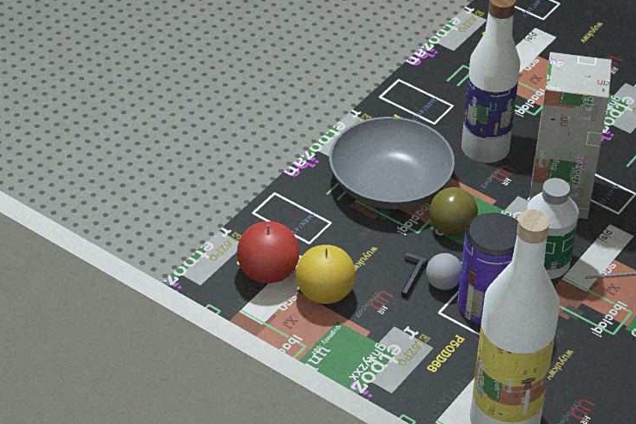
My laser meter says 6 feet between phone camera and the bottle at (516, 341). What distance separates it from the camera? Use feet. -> 6 feet
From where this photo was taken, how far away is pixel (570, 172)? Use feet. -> 7 feet
